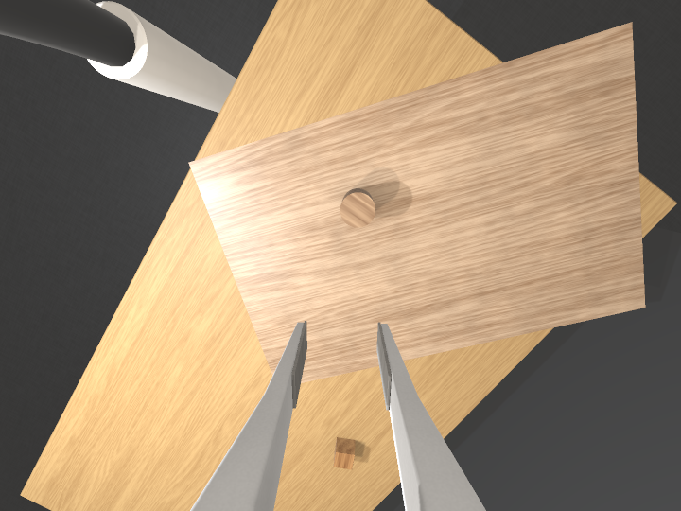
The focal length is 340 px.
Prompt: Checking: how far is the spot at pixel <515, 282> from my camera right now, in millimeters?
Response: 524

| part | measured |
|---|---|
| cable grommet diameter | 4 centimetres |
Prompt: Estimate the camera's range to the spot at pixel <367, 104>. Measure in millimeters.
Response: 462

